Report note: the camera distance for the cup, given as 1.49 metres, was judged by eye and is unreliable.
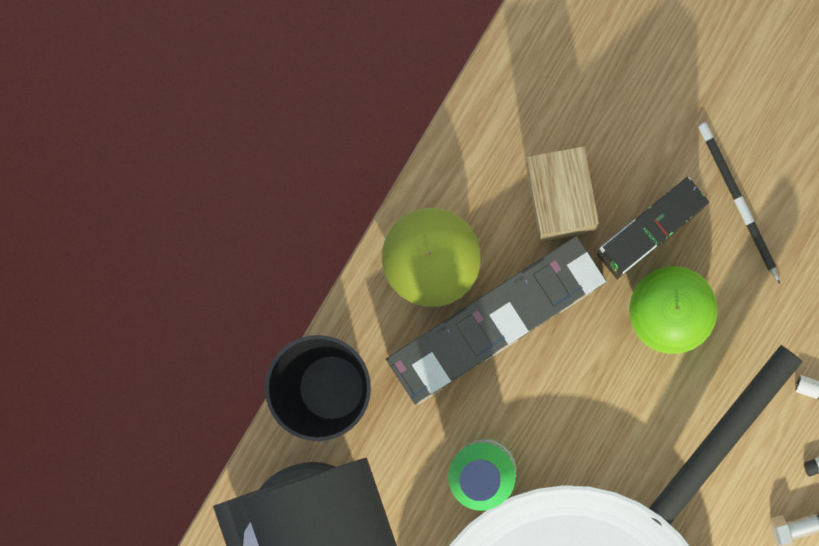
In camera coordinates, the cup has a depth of 1.25 metres.
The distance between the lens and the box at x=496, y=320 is 1.22 metres.
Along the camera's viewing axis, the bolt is 1.24 metres out.
